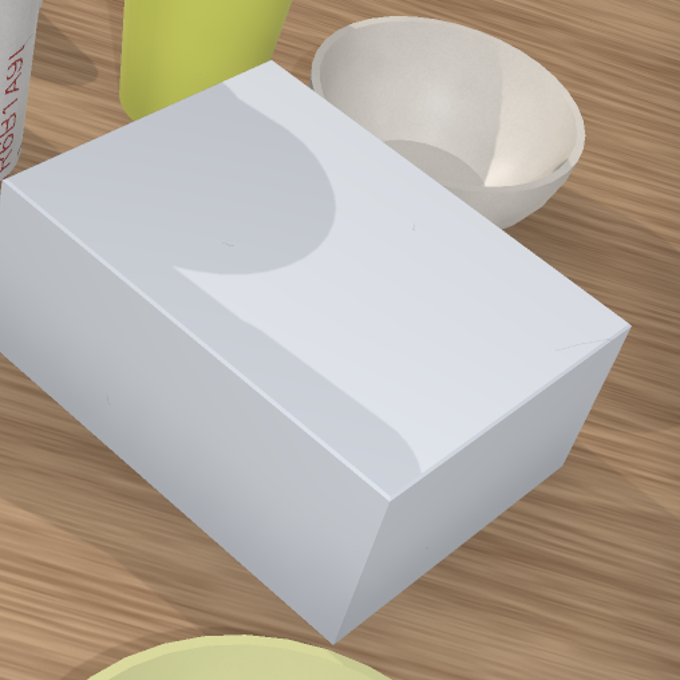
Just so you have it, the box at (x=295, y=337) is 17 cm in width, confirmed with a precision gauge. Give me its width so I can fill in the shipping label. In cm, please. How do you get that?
Real span ≈ 17.0 cm (your figure)
So the width is 17.0 cm.
